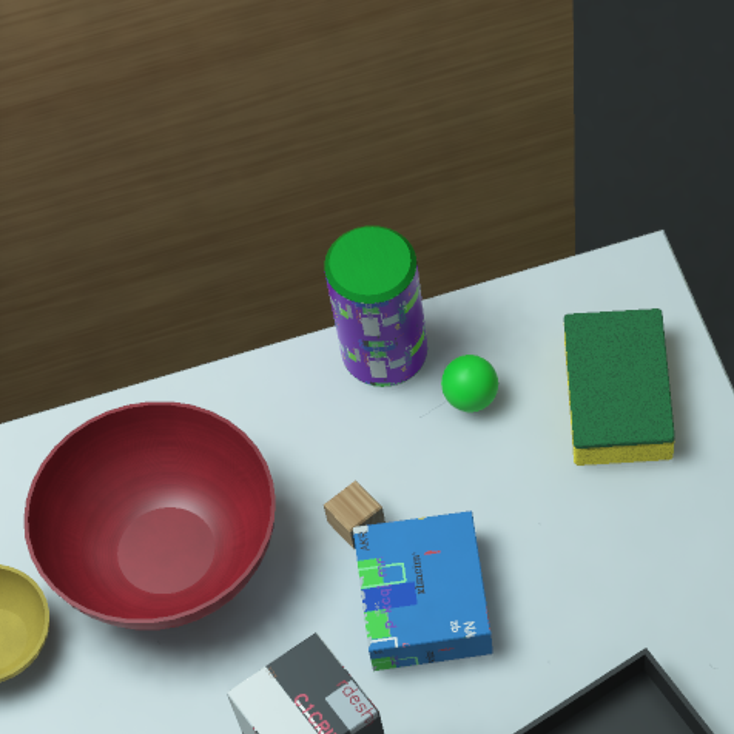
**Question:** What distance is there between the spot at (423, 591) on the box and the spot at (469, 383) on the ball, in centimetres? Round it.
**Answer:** 17 centimetres.

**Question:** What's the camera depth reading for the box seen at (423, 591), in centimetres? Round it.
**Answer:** 150 centimetres.

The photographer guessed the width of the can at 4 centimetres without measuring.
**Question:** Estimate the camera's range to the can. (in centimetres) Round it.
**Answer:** 151 centimetres.

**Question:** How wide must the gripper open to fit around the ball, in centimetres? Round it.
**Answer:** 4 centimetres.

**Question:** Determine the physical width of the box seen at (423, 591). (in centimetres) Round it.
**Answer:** 8 centimetres.

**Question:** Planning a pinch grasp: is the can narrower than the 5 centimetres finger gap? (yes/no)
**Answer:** No.

